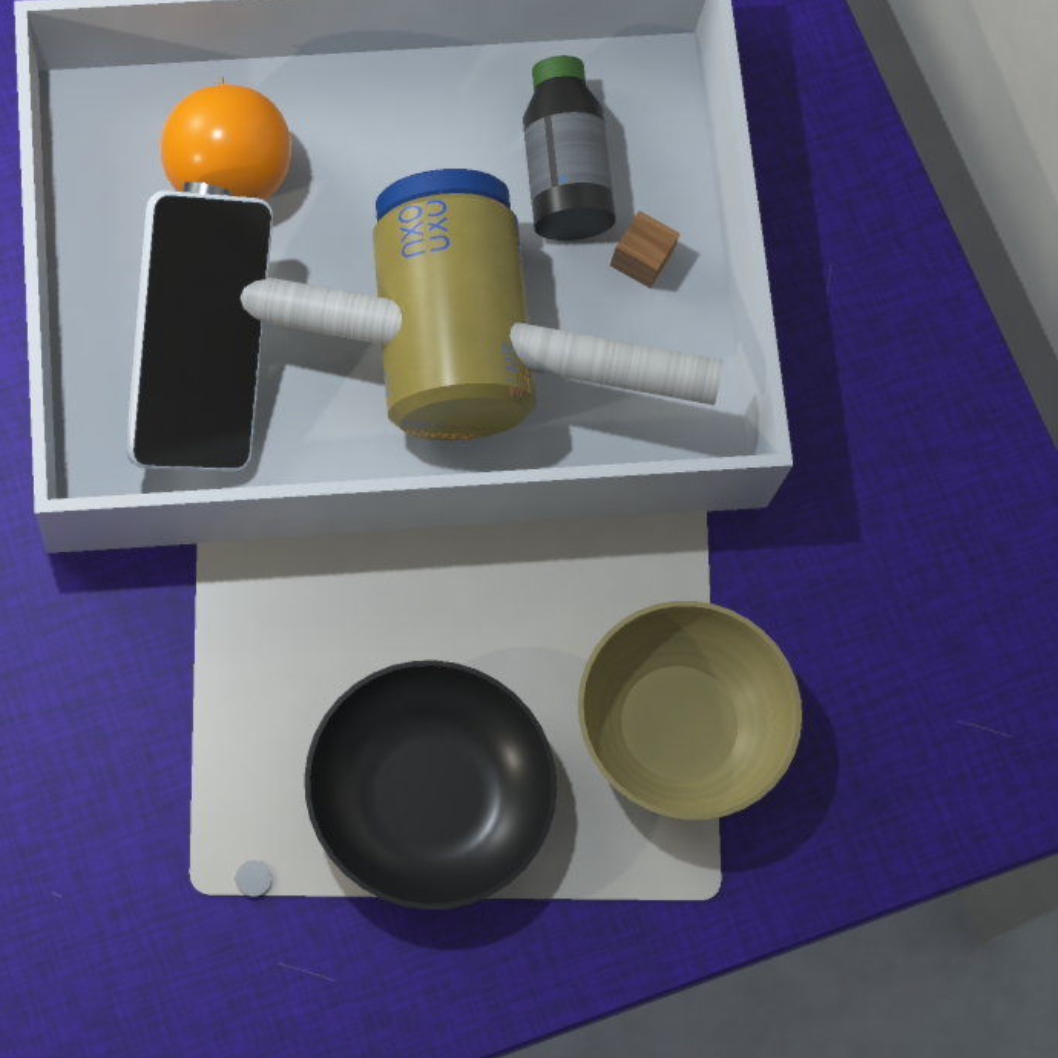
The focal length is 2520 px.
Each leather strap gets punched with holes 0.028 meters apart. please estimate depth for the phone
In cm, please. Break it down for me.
True size ≈ 14.9 cm
Edge pixels: (187, 470), (211, 195)
Size in the image = √((211 - 187)² + (470 - 195)²) = 276 px
Depth = focal length × true size / size in the image = 2520 × 14.9 / 276 = 136.0 cm
